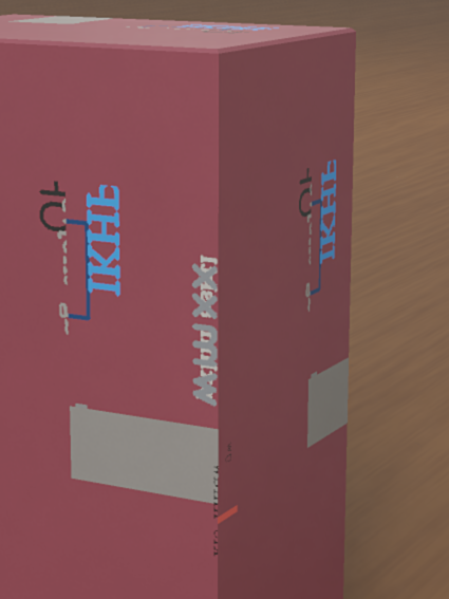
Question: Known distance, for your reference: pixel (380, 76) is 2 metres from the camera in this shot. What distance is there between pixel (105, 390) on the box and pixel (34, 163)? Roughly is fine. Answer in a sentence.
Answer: I get 0.05 metres.

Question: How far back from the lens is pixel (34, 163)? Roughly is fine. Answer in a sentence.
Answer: That's 0.37 metres.

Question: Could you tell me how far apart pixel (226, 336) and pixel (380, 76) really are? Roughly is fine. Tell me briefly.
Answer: Straight line: 1.67 metres.

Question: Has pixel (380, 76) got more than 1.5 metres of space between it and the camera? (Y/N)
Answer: Y

